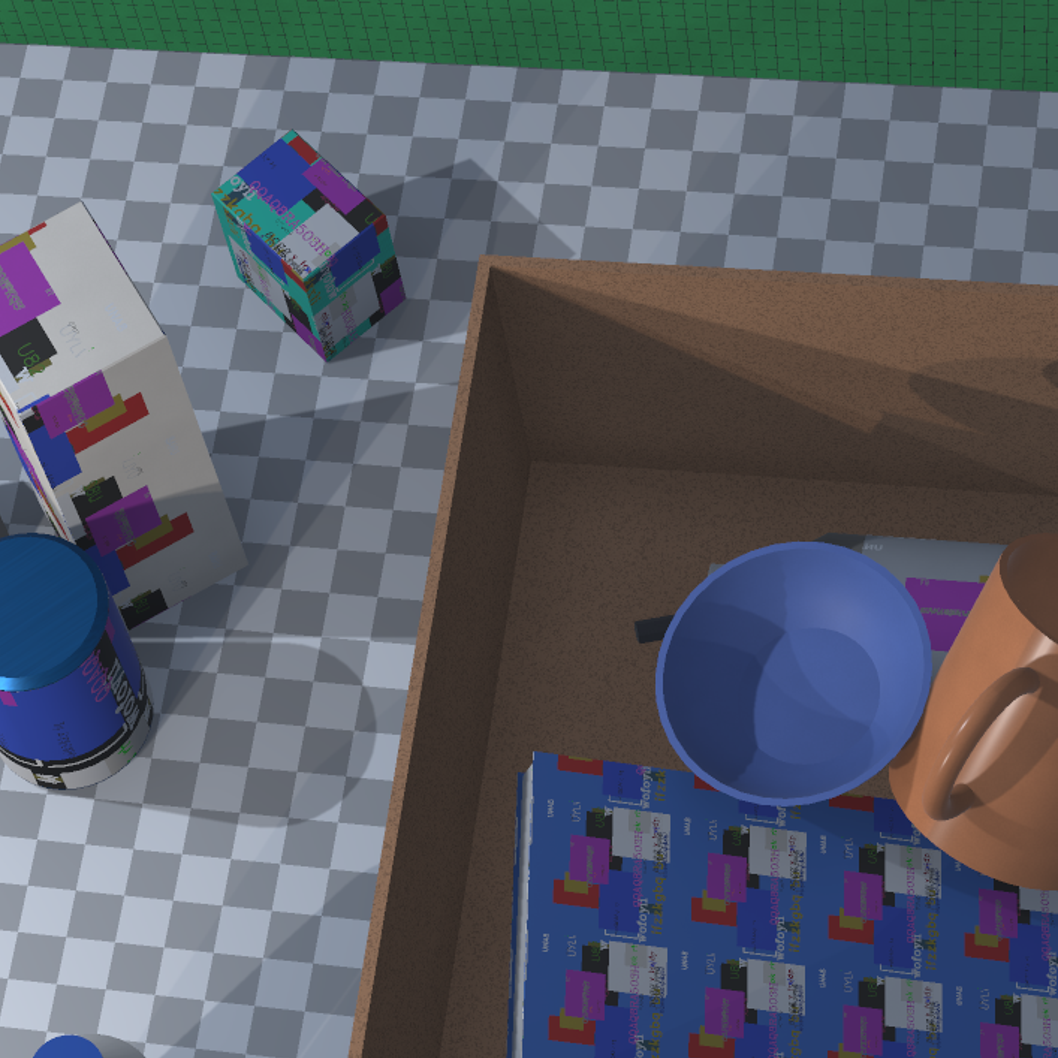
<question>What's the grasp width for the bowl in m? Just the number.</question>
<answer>0.11</answer>
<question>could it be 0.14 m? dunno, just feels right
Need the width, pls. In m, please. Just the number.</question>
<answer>0.11</answer>
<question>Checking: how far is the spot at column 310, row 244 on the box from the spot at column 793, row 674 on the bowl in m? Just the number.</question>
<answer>0.32</answer>
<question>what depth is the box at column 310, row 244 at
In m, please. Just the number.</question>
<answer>1.75</answer>
